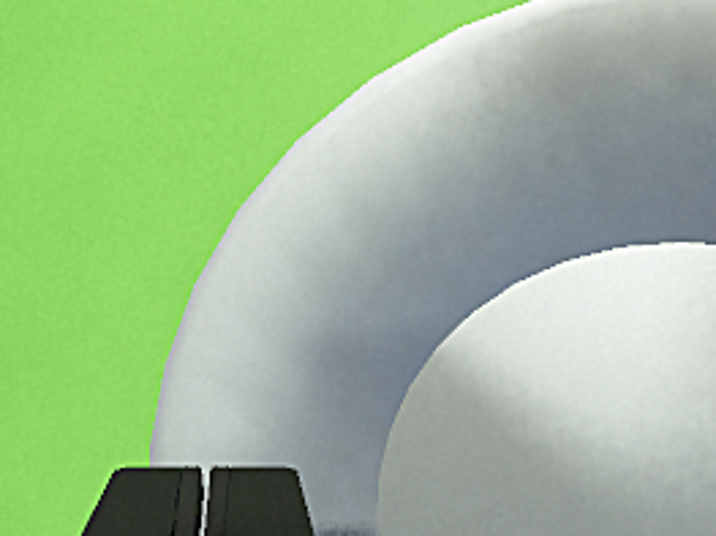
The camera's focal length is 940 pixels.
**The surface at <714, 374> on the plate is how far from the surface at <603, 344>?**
about 1.5 cm

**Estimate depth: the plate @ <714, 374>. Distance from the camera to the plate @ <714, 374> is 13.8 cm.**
13.8 cm

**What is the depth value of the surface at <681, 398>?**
about 14 cm

